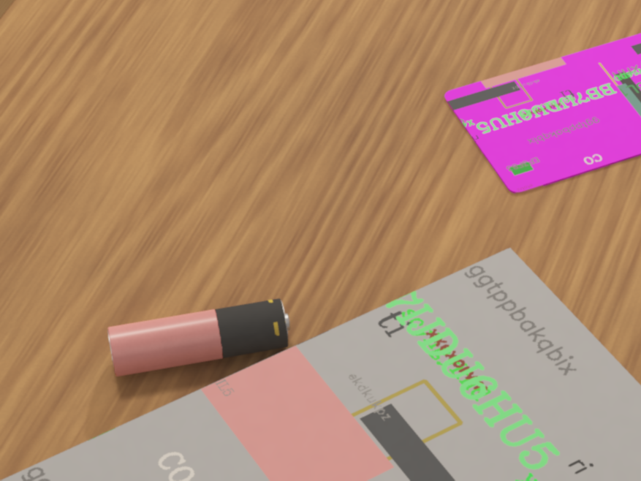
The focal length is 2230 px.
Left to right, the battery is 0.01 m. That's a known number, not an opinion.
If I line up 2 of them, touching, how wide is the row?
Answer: 0.02 m.
